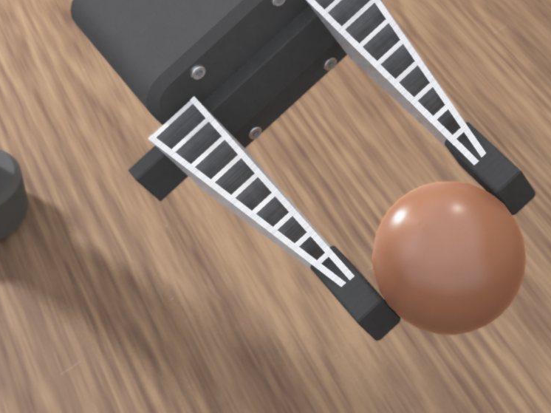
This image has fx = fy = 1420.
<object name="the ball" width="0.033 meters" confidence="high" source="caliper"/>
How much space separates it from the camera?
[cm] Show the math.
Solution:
True size = 3.3 cm (given)
Edges: (372, 258), (525, 258)
Apparent size = 525 - 372 = 153 px
Depth = focal length * true size / apparent size = 1420 * 3.3 / 153 = 30.6 cm
